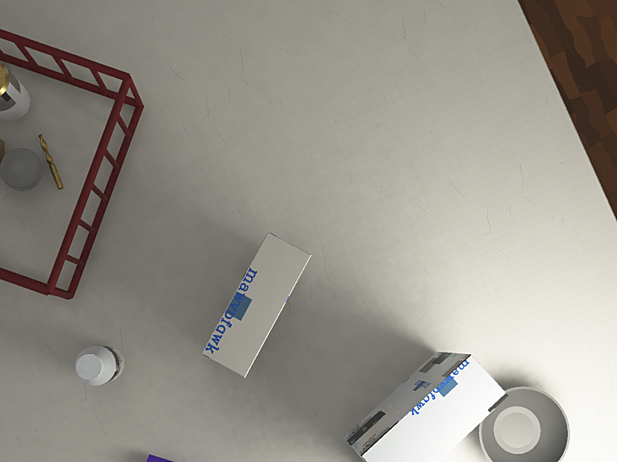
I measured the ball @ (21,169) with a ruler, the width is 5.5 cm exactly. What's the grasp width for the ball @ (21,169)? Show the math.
Actual size = 5.5 cm (as stated)
No estimate is needed, so the answer is 5.5 cm.
